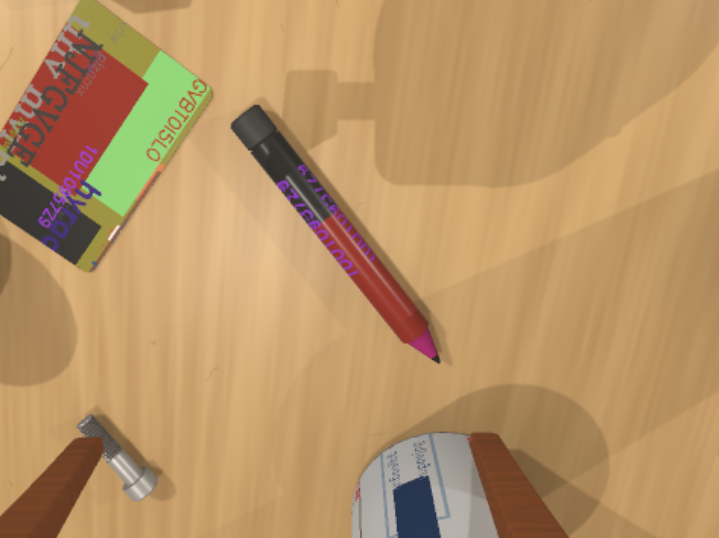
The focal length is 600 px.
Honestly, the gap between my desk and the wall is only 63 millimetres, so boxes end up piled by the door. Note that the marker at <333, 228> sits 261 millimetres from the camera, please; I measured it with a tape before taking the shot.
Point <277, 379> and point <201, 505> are 85 millimetres apart.
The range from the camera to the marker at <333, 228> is 261 millimetres.
